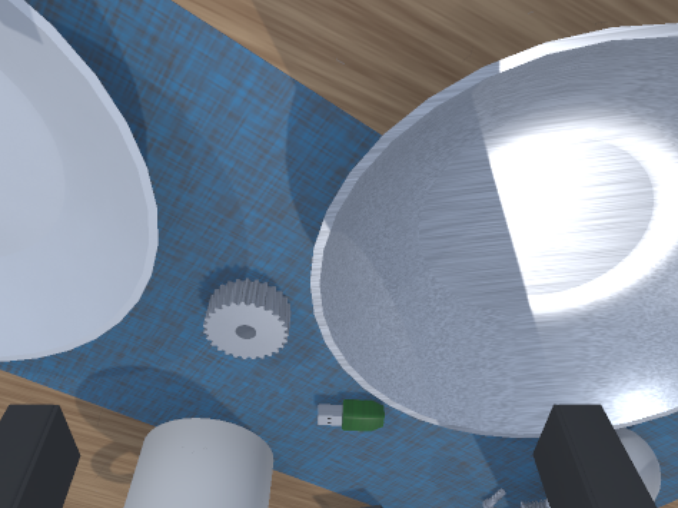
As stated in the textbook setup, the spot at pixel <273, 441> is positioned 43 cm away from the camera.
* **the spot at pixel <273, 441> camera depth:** 43 cm
